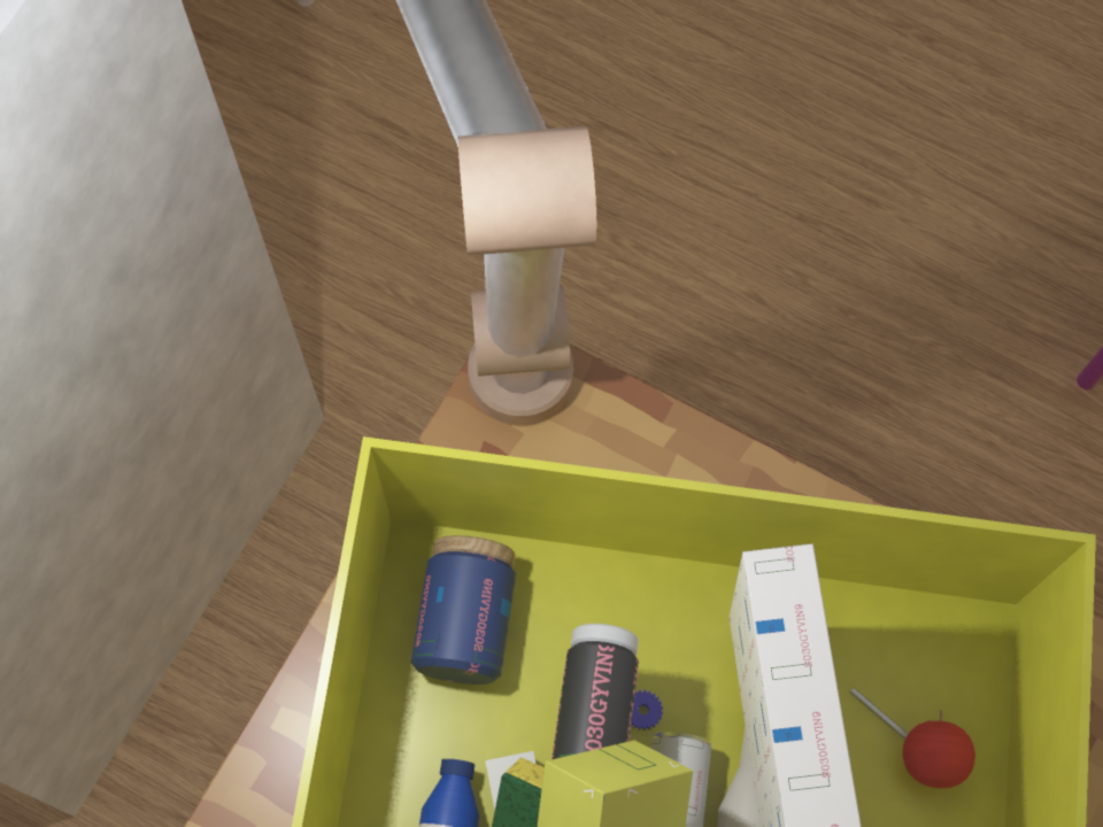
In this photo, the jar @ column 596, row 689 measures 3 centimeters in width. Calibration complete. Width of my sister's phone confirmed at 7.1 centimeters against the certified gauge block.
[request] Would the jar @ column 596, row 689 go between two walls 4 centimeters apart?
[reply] Yes
